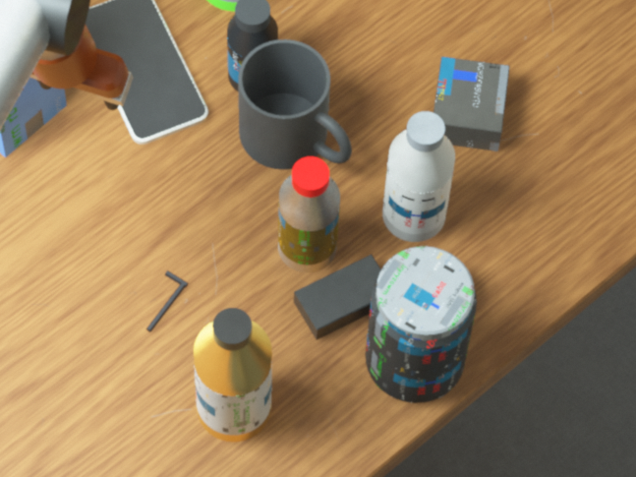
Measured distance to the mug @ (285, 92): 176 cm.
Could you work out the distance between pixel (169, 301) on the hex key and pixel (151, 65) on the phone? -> I get 20 cm.
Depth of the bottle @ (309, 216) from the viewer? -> 162 cm.
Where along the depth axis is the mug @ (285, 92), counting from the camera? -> From what you told me, 176 cm.
